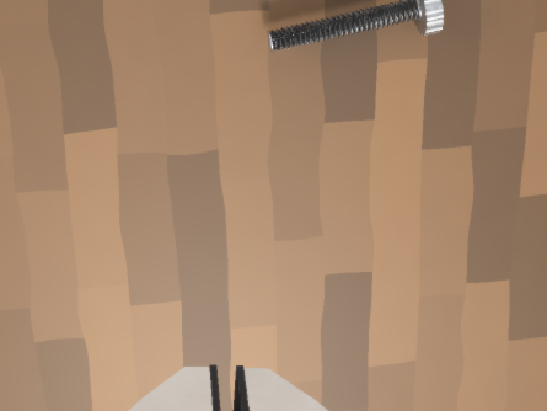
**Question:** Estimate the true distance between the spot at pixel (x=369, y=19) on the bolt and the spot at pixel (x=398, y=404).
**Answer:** 12.5 centimetres

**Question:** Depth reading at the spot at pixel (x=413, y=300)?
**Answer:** 28.9 centimetres

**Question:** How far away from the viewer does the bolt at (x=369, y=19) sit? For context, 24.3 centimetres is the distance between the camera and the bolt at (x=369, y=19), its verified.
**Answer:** 24.3 centimetres

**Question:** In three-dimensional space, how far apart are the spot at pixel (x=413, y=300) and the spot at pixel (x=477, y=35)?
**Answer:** 8.1 centimetres

